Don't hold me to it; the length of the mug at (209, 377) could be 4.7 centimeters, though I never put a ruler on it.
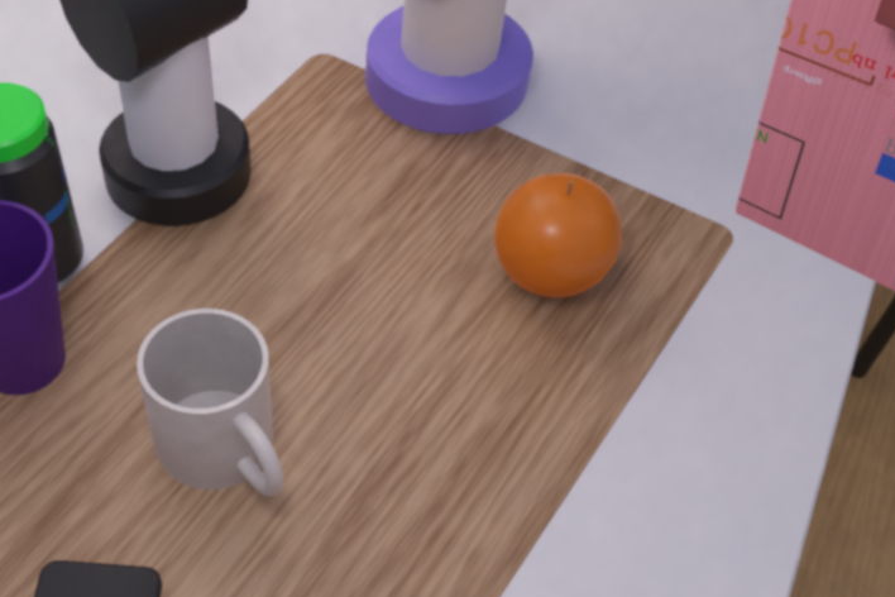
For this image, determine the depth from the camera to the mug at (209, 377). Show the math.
Actual size ≈ 10.4 cm
Edges: (196, 310), (218, 489)
Size in pixels = sqrt((218 - 196)^2 + (489 - 310)^2) = 180 px
Focal length ≈ 1110 px
Distance = focal length * actual size / size in pixels = 1110 * 10.4 / 180 = 64.1 cm
